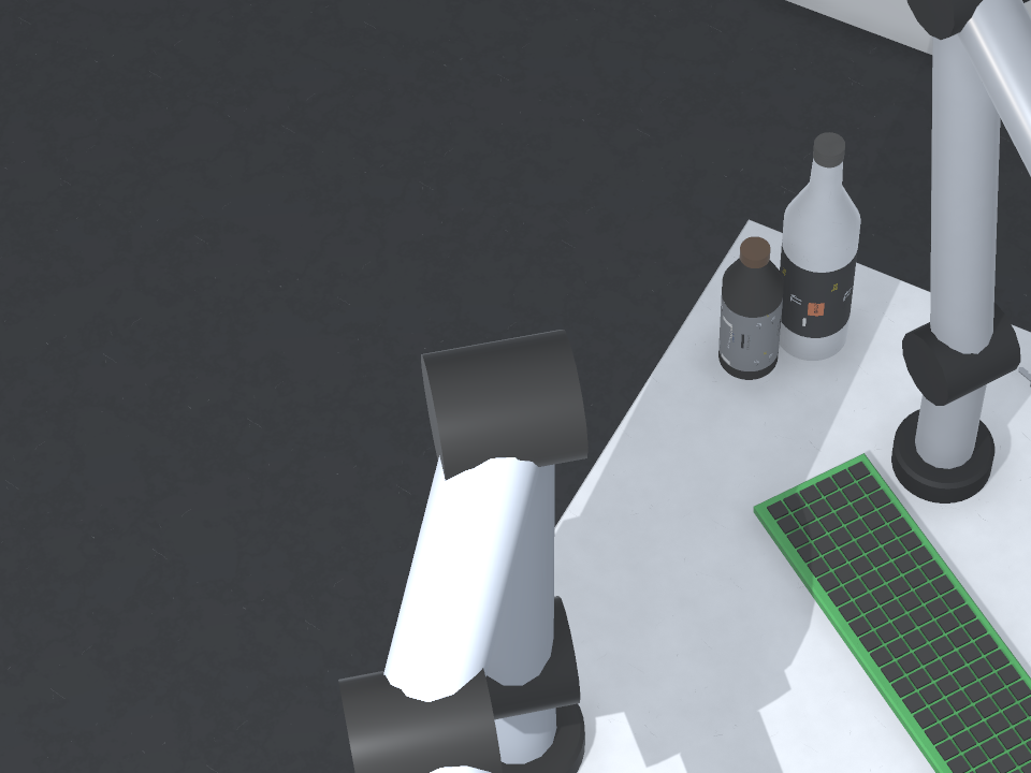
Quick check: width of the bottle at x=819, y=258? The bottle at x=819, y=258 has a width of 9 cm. 9 cm
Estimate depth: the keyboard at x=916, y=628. 309 cm
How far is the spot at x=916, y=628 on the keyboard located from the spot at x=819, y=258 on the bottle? 45 cm
